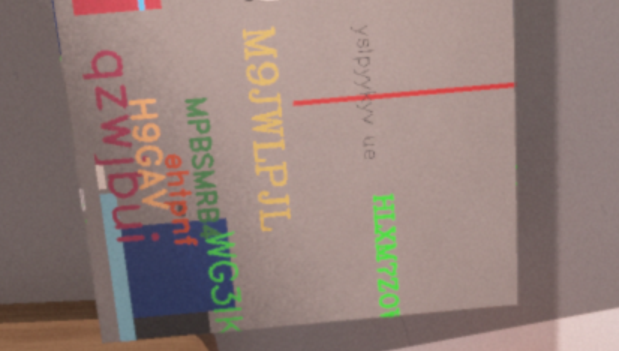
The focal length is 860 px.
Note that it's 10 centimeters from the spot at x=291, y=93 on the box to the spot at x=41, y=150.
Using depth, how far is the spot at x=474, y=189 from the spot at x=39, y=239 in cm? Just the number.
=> 15.4
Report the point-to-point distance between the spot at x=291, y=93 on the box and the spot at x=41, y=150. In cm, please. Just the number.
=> 10
